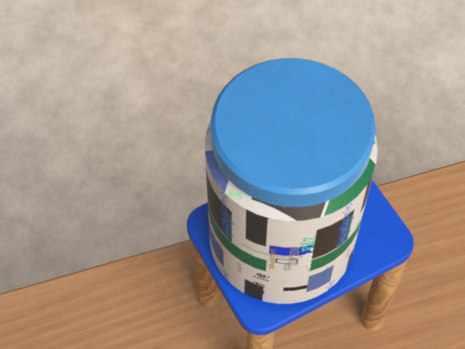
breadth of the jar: 0.08 meters
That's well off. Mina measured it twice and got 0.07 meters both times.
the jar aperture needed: 0.07 meters
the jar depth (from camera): 0.35 meters
